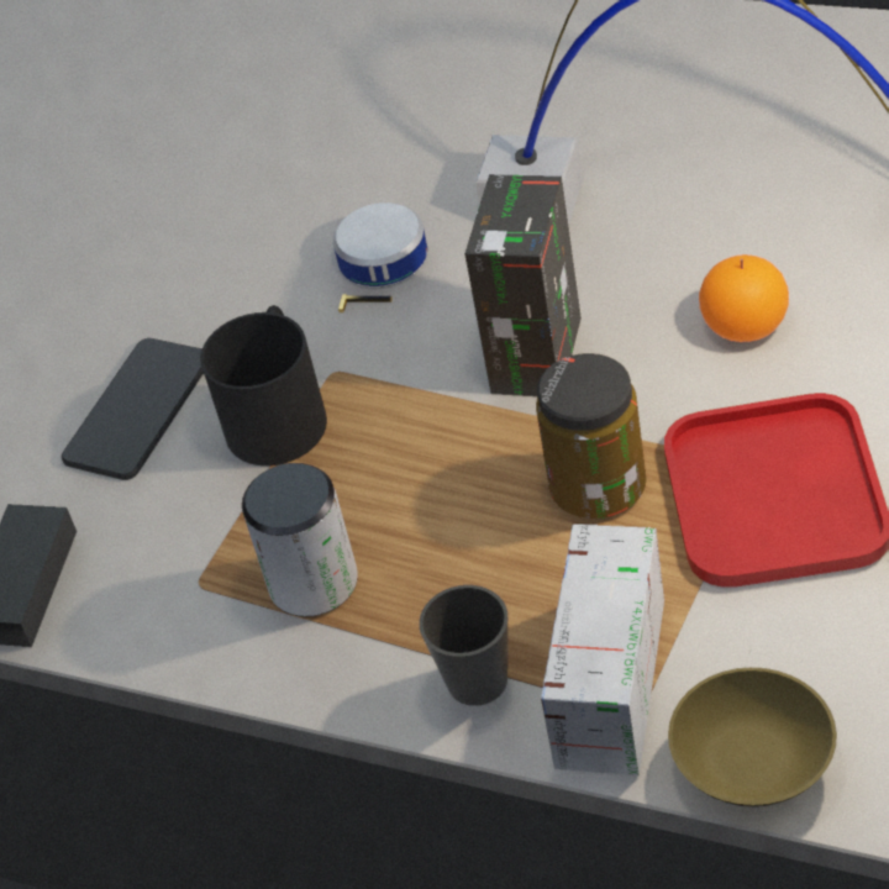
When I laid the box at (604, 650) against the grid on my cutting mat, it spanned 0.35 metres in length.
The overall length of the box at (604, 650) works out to 0.35 metres.
